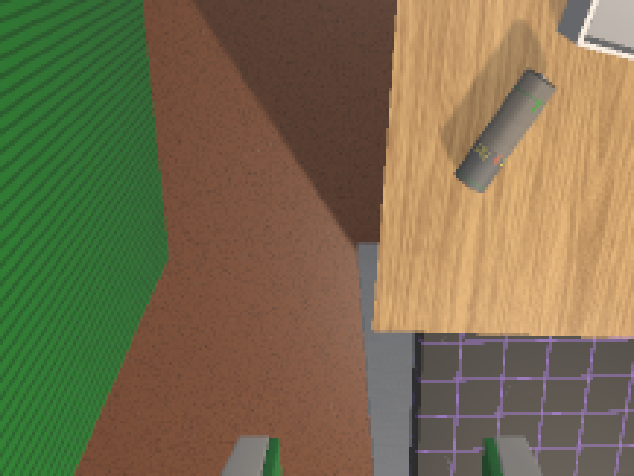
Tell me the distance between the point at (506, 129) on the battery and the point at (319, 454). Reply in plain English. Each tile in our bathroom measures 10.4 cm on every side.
The vector from the point at (506, 129) on the battery to the point at (319, 454) has a length of 119.7 cm.

